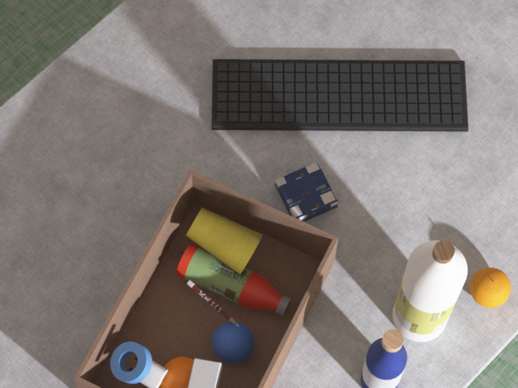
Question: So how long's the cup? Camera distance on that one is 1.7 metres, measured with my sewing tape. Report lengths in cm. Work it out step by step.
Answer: Depth = 170.0 cm (from the question)
Edges: (193, 221), (251, 254)
Size in pixels = sqrt((251 - 193)^2 + (254 - 221)^2) = 67 px
Focal length: about 1430 px
True size = depth * size in pixels / focal length = 170.0 * 67 / 1430 = 8.0 cm
